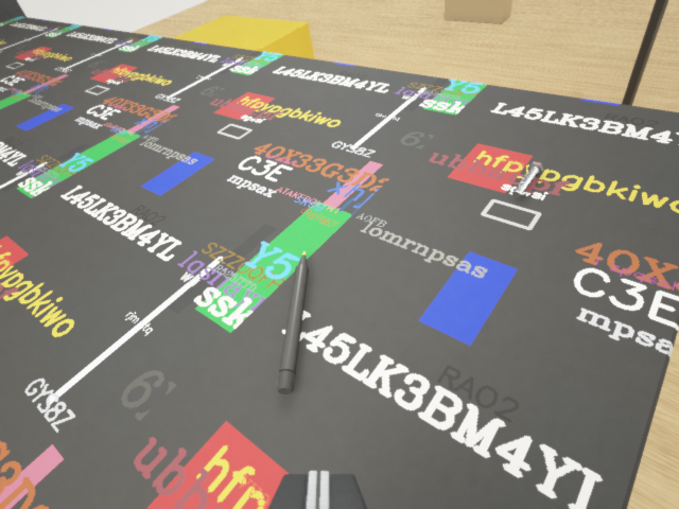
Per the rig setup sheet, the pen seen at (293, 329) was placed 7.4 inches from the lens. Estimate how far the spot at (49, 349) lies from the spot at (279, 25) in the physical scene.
~61.6 inches.

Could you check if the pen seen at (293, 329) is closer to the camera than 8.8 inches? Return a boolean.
True

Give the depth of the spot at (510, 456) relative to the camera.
~5.7 inches.

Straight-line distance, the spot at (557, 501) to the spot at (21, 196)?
~14.9 inches.

